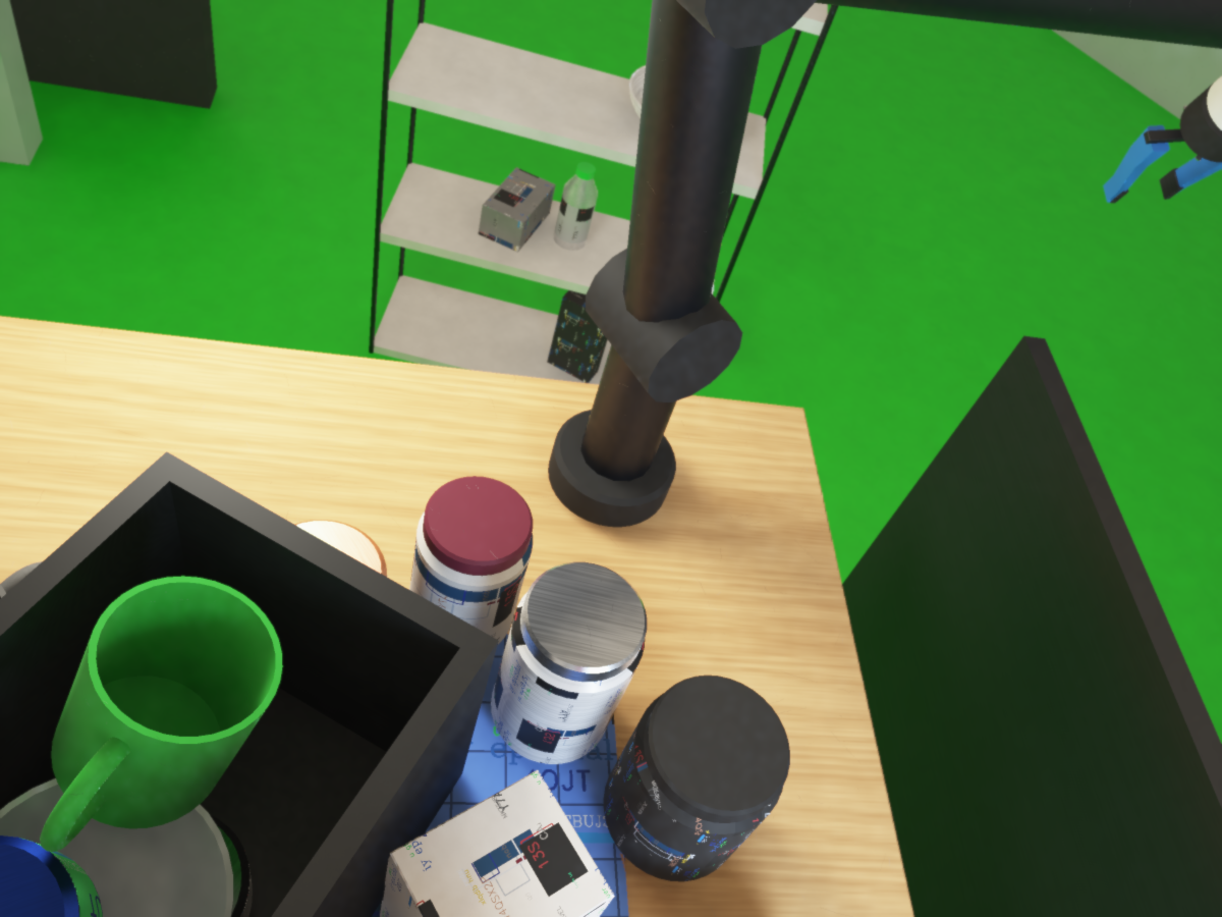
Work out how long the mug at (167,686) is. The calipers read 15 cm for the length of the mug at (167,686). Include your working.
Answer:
True span = 15.0 cm (from the question)
Answer: 15.0 cm
